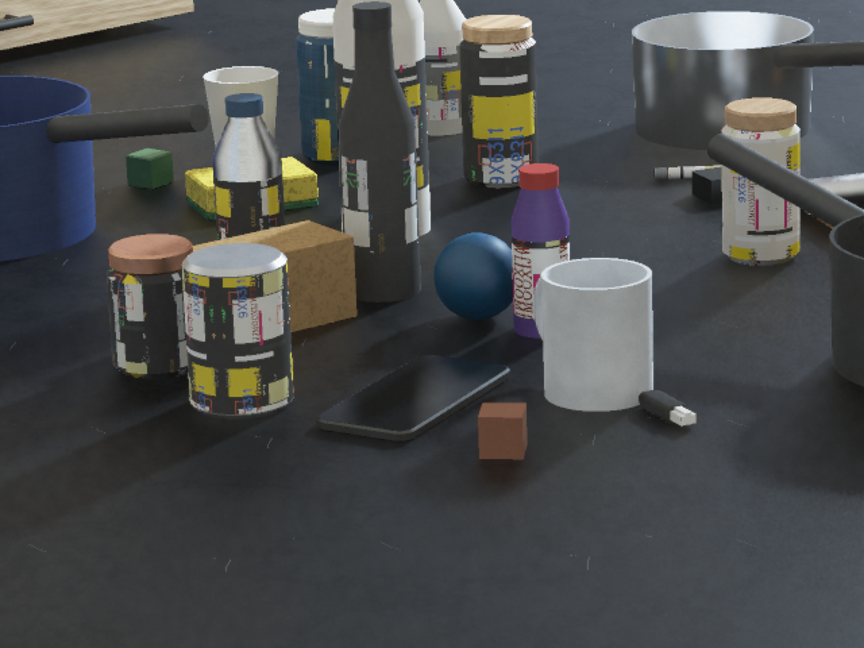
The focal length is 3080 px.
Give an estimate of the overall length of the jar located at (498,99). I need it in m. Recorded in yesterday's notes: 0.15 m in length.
0.15 m.
